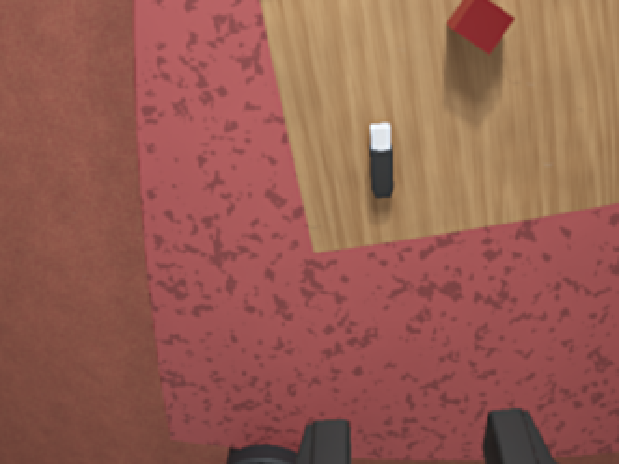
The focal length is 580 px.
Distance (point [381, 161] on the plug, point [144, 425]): 1.292m
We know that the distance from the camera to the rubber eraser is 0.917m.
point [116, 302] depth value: 1.243m
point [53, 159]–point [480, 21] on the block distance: 0.995m
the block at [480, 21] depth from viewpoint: 0.31m
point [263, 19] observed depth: 0.345m
